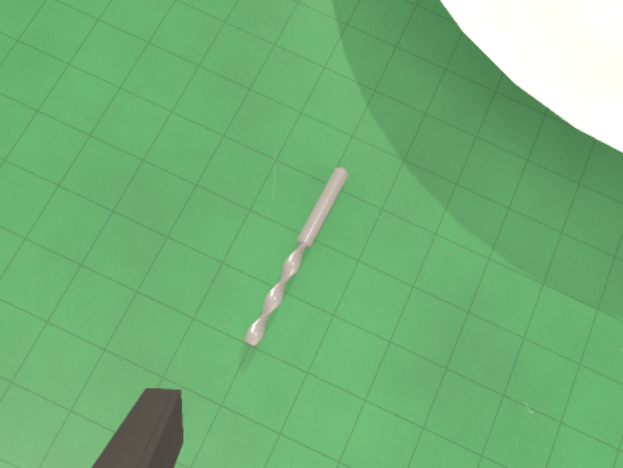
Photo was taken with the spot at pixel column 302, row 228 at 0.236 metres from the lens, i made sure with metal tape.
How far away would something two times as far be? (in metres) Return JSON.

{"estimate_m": 0.472}

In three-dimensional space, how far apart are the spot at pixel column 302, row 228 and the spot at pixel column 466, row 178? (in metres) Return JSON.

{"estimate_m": 0.067}

